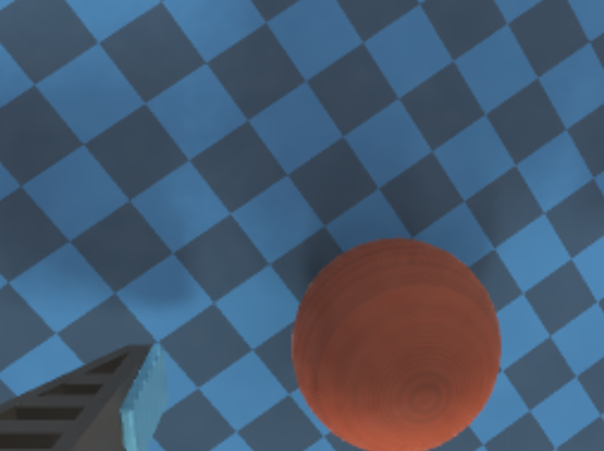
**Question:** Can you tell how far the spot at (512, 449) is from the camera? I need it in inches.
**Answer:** 7.2 inches.

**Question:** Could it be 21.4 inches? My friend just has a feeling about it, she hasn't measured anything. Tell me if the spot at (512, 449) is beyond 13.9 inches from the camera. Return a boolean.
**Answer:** False

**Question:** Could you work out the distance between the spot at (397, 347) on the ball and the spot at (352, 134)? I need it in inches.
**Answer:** The distance is about 1.8 inches.

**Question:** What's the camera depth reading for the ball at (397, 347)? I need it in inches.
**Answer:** Around 5 inches.

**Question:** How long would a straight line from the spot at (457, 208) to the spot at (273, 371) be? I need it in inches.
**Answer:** Estimated: 2 inches.

